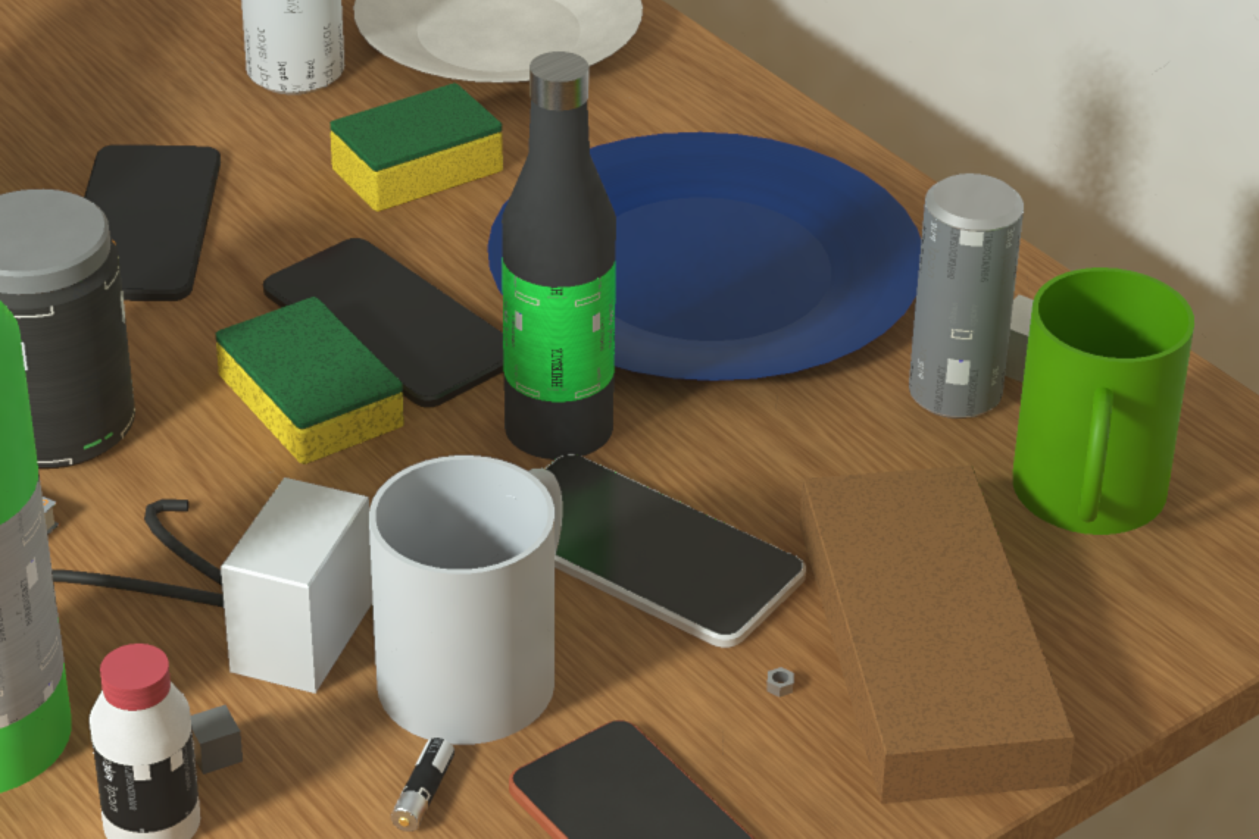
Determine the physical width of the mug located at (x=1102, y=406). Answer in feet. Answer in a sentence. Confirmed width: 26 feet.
About 0.3 feet, going by the photo. Is 26 feet a typo?
